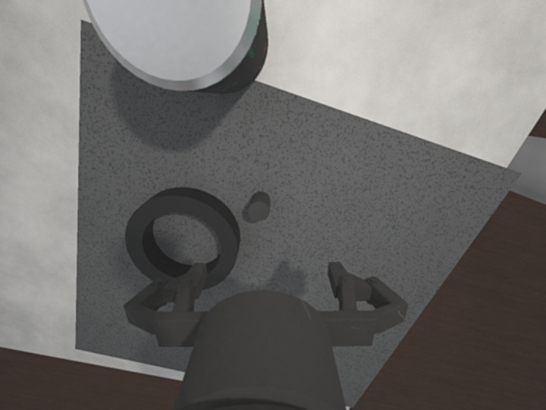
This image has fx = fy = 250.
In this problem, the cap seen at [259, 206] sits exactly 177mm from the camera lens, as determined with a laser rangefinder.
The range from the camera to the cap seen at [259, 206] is 177mm.
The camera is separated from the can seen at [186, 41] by 83mm.
